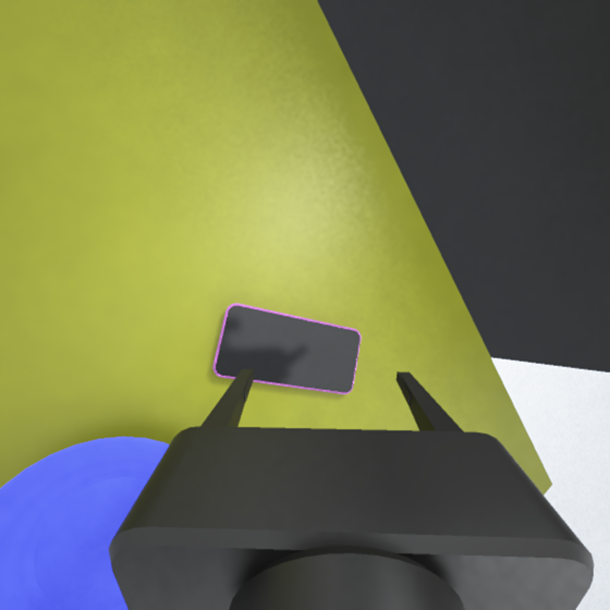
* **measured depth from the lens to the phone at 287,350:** 26 centimetres
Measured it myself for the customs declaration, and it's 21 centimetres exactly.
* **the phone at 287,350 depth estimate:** 21 centimetres
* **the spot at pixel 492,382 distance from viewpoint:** 28 centimetres
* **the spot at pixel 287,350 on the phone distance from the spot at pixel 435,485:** 15.6 centimetres
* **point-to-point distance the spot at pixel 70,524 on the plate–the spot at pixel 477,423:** 34.1 centimetres
